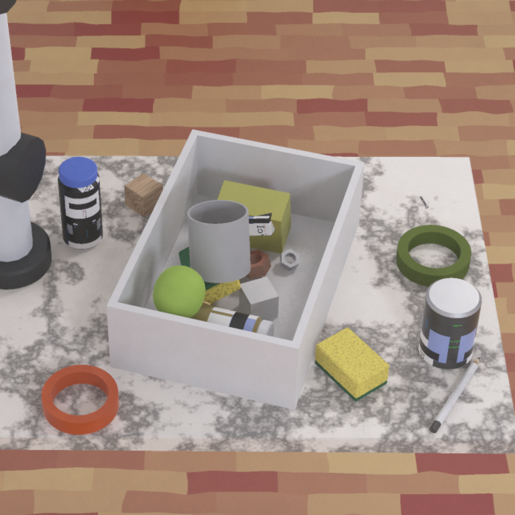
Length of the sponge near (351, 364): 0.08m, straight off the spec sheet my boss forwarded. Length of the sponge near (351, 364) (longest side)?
0.08m

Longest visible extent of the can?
About 0.1m

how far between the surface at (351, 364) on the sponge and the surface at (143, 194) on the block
About 0.37m

